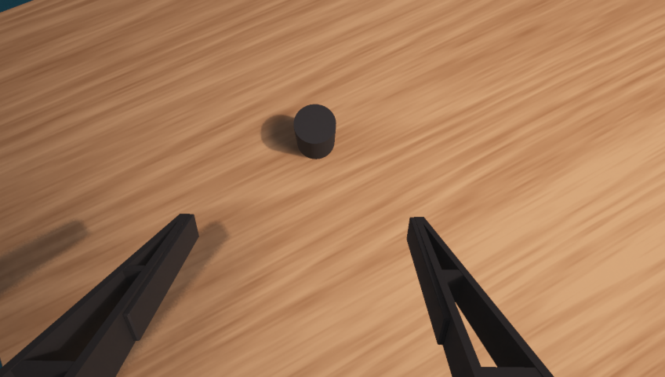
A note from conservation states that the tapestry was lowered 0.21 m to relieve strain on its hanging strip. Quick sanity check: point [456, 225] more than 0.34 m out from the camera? No.
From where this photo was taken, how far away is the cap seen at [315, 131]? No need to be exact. 0.2 m.
